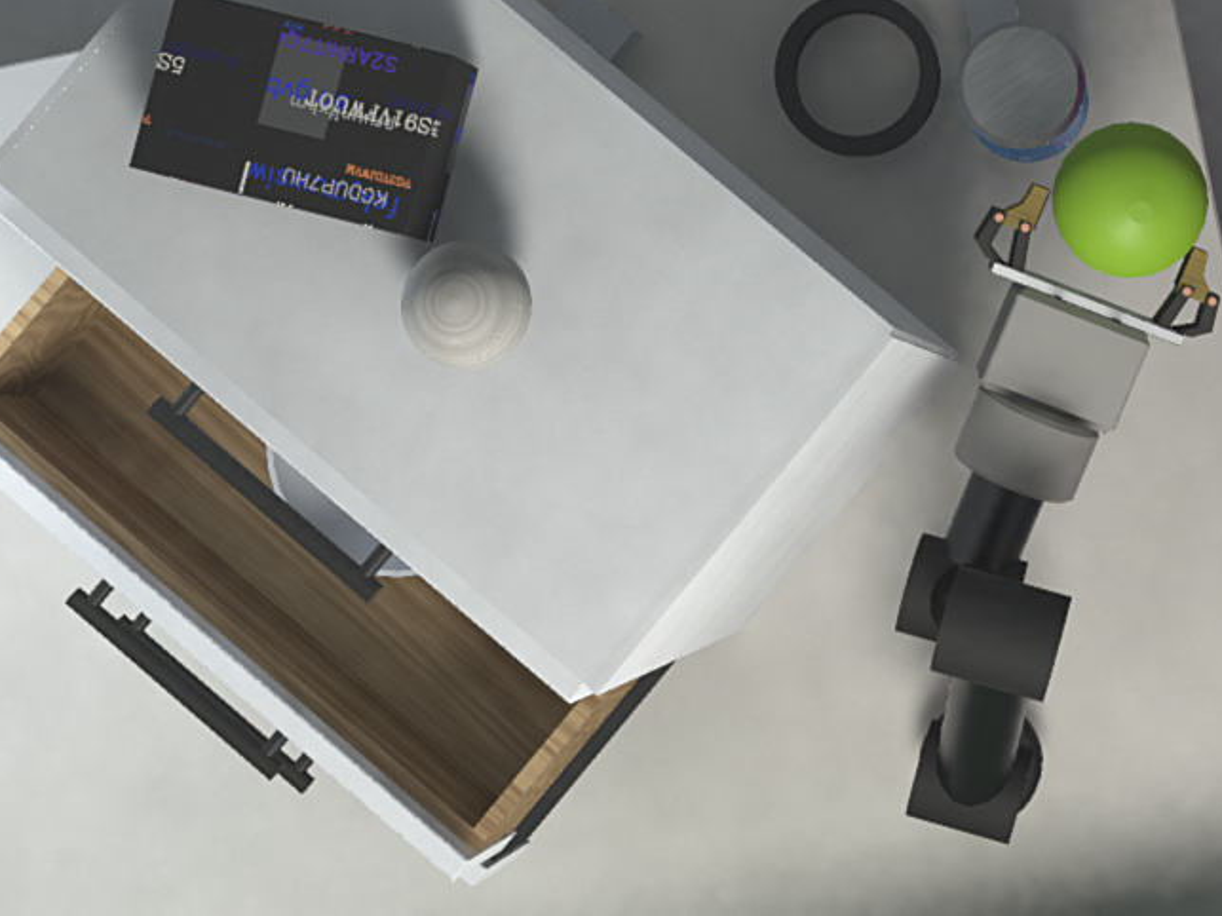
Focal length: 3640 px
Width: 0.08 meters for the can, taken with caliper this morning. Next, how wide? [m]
0.08
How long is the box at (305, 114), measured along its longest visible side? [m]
0.15
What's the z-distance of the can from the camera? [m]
2.29
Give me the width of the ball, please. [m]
0.06
